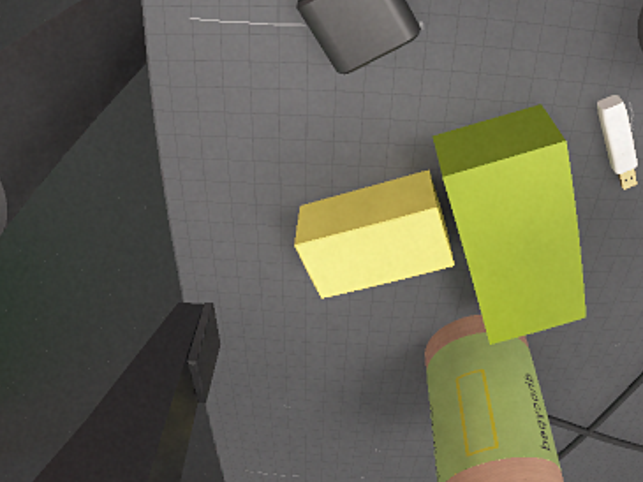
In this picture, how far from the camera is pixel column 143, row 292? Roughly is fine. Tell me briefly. 52 in, roughly.
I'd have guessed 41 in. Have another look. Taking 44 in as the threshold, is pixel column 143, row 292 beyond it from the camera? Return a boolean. True
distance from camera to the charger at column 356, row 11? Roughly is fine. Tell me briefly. Roughly 8 in.
